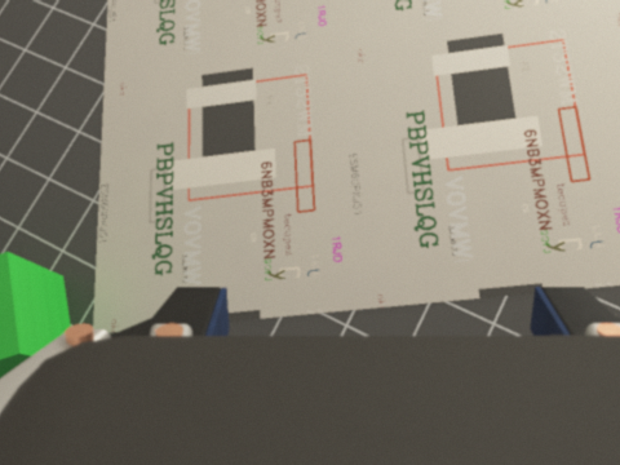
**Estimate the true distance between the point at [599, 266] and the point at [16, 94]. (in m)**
~0.331 meters.

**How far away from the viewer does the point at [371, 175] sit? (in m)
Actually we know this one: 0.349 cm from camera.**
Roughly 0.349 meters. The 0.349 cm figure must have the wrong number or unit.

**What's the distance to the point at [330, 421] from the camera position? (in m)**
~0.059 meters.

